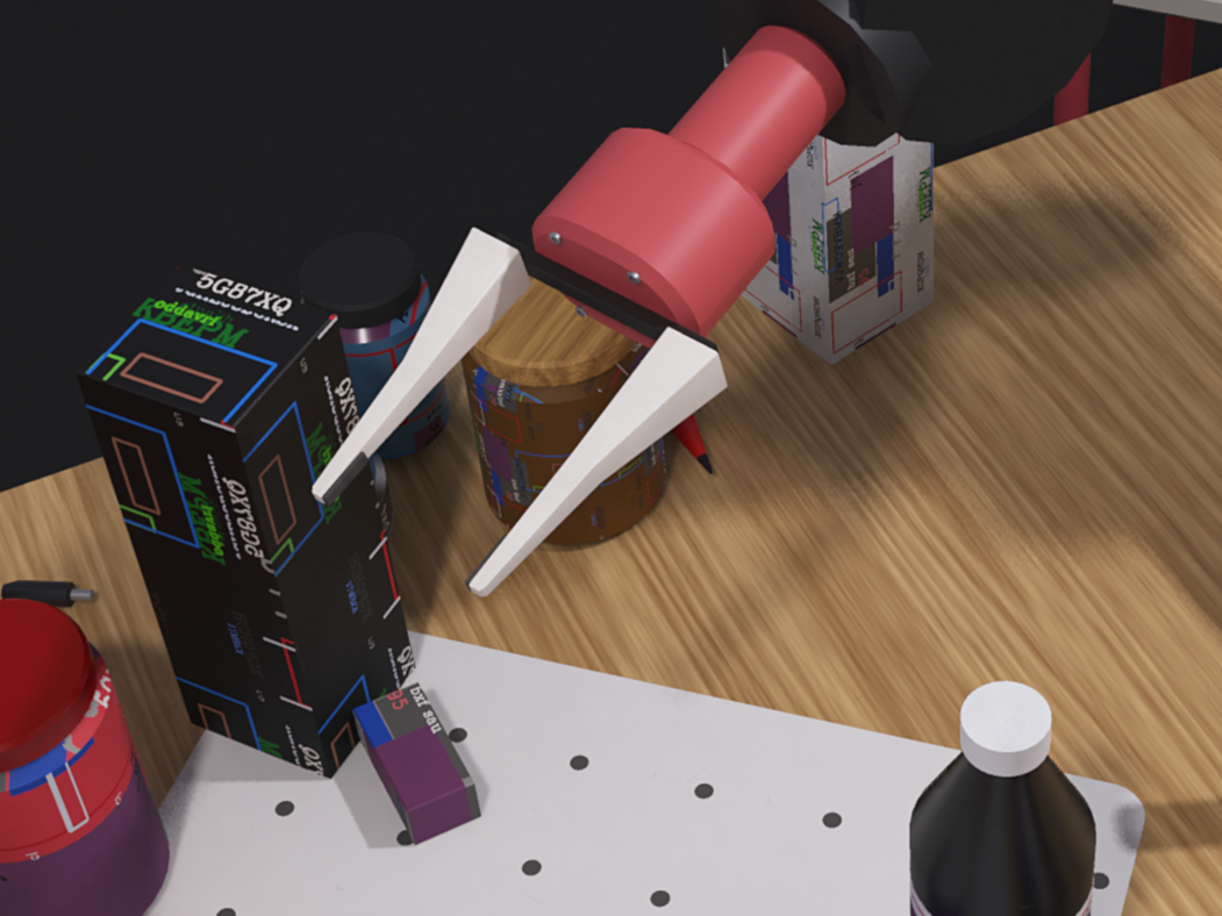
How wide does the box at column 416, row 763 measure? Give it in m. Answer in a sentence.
The span of the box at column 416, row 763 from edge to edge is 0.034m.
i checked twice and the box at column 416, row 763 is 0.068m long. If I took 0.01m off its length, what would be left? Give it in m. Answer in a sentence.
That would be 0.058m.
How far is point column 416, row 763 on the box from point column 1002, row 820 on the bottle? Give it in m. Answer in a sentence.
A straight line from point column 416, row 763 on the box to point column 1002, row 820 on the bottle would be 0.32m long.
